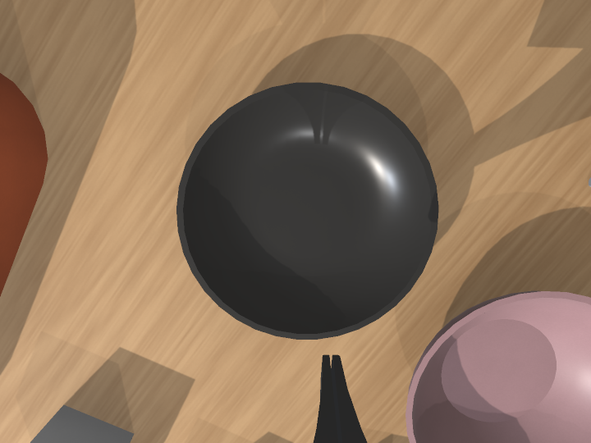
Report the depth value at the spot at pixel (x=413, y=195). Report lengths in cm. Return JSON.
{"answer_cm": 17.8}
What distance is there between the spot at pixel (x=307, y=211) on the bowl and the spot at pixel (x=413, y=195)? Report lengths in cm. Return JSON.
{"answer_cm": 5.1}
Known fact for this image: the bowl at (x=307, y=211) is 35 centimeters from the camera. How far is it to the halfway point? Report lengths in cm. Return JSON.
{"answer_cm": 17.5}
